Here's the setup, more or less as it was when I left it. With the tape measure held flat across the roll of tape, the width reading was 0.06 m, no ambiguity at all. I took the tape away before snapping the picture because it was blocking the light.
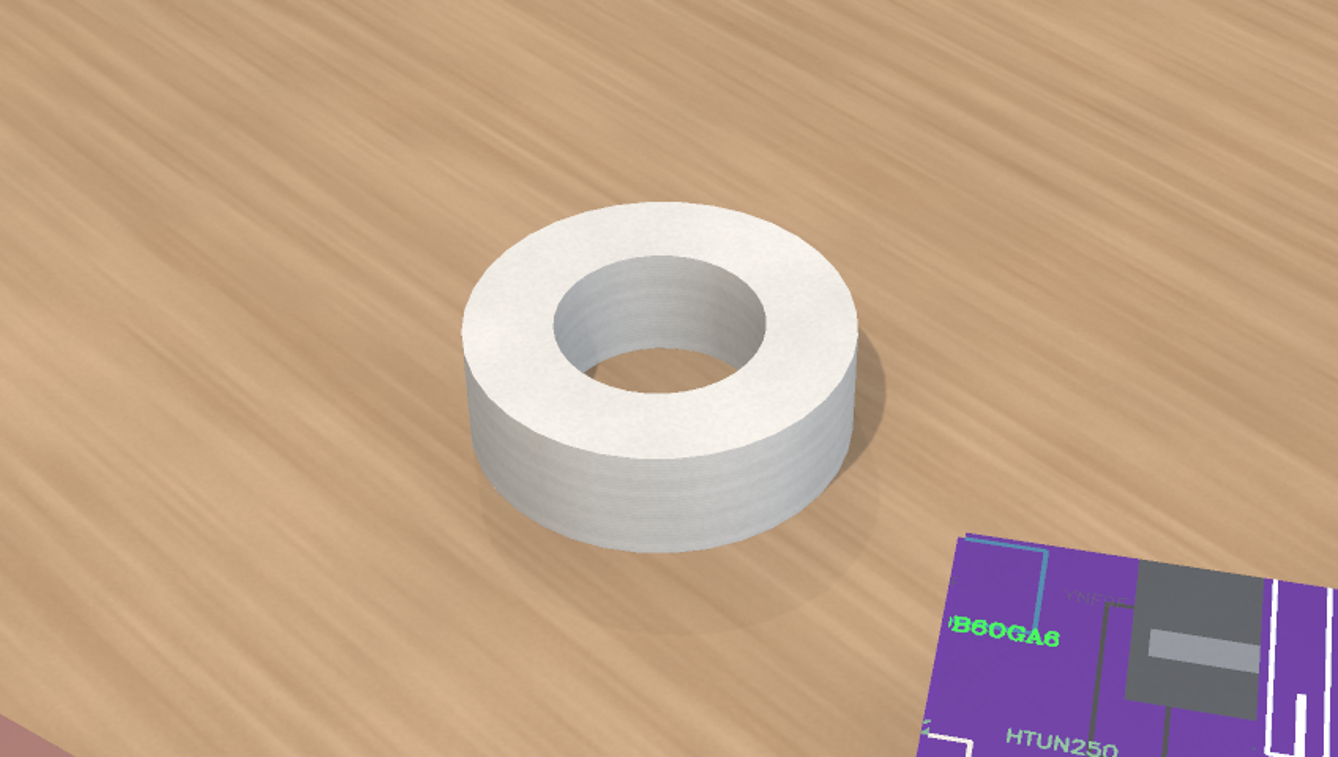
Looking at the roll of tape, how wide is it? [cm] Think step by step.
Actual span = 6.0 cm (given)
So the width is 6.0 cm.
